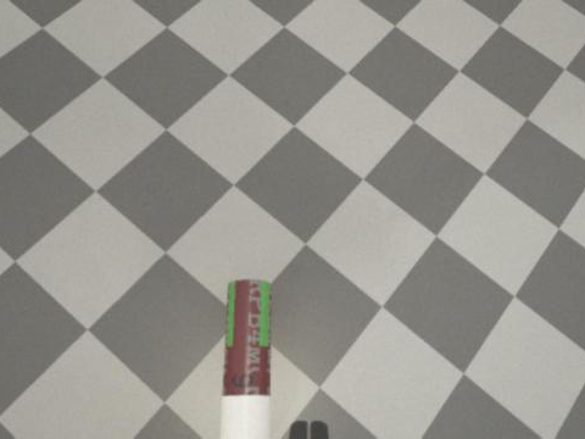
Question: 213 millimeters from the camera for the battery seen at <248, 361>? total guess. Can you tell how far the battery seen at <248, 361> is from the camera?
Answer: 187 millimeters

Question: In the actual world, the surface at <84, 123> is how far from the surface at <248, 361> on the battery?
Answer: 139 millimeters

